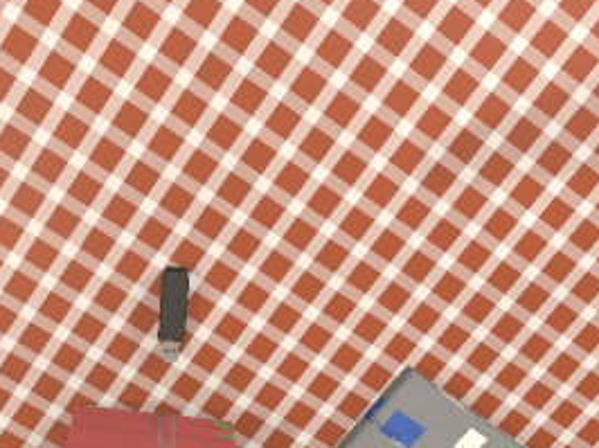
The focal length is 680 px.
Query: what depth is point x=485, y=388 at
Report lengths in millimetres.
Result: Approximately 398 millimeters.
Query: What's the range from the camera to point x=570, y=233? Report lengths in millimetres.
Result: Approximately 383 millimeters.
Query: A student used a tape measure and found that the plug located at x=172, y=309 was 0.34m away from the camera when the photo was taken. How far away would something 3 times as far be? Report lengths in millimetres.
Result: 1020 millimeters.
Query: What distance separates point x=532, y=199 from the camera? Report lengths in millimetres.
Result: Approximately 374 millimeters.
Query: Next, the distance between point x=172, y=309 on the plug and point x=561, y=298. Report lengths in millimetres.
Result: Approximately 211 millimeters.
